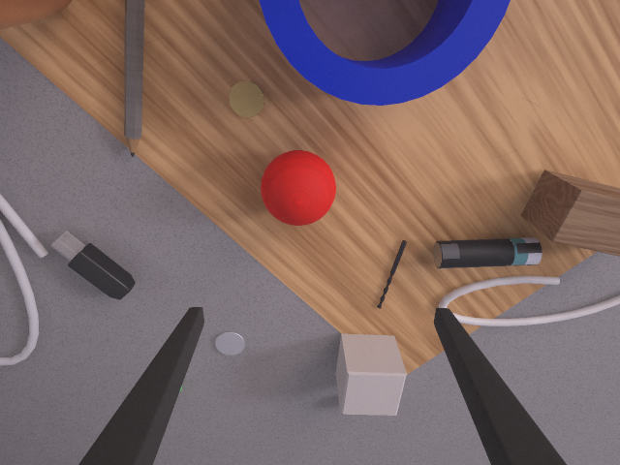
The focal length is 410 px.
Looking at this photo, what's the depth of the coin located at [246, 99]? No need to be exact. 23 centimetres
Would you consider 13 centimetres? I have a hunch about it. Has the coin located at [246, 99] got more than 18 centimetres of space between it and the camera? Yes
